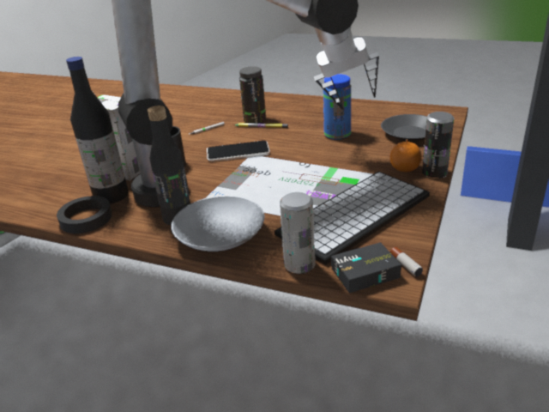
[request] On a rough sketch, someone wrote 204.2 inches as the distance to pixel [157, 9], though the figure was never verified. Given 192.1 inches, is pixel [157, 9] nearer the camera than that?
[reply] yes
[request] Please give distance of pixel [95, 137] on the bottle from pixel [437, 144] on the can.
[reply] 27 inches
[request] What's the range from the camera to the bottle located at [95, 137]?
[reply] 41.6 inches
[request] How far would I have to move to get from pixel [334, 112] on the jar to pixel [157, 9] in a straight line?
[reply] 128.7 inches
